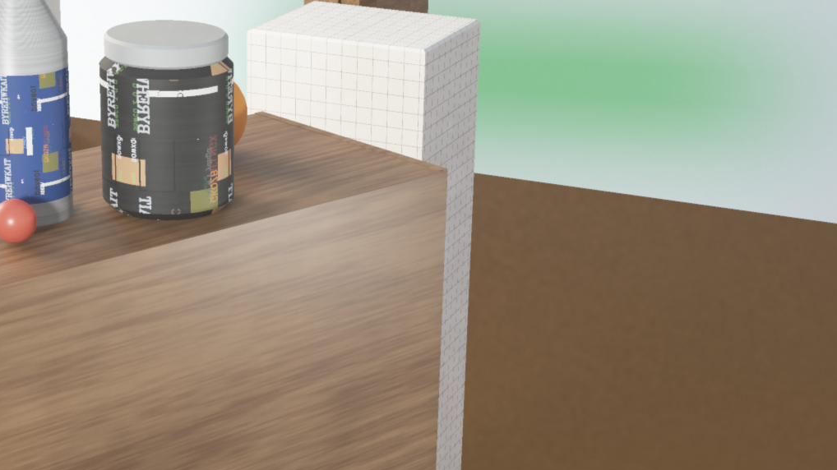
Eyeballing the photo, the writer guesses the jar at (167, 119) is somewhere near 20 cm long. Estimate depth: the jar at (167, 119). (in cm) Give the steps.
True span ≈ 13.0 cm
Endpoints: (166, 20), (166, 219)
Span in pixels = 219 - 20 = 199 px
Focal length ≈ 1960 px
Depth = focal length × true span / span in pixels = 1960 × 13.0 / 199 = 128.0 cm
